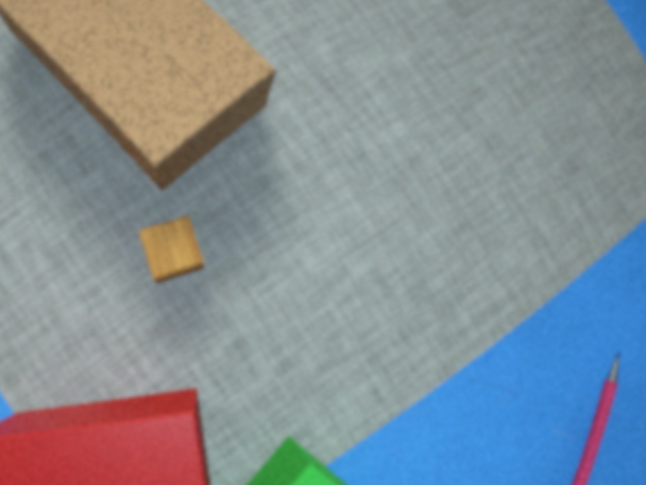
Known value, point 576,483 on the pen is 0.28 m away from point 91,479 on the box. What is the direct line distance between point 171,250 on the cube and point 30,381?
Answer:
Straight line: 0.103 m.
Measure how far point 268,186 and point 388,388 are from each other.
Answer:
It comes to 0.123 m.
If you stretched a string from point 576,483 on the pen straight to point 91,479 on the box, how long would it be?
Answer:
0.28 m
